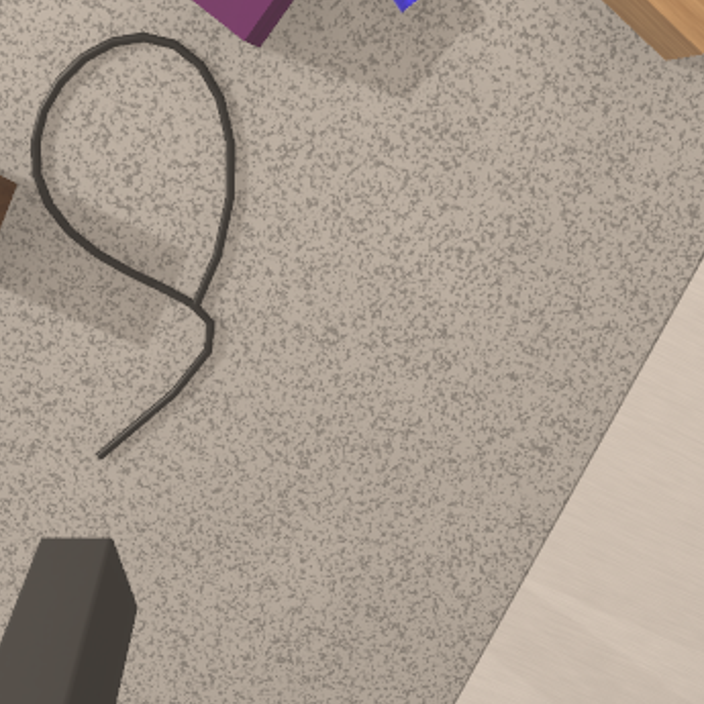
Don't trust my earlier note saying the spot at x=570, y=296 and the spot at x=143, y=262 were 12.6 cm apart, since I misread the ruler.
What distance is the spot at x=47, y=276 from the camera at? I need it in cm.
34.5
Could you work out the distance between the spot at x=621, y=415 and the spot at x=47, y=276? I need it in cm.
108
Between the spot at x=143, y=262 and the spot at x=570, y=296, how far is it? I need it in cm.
17
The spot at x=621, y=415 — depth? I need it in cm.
127.9
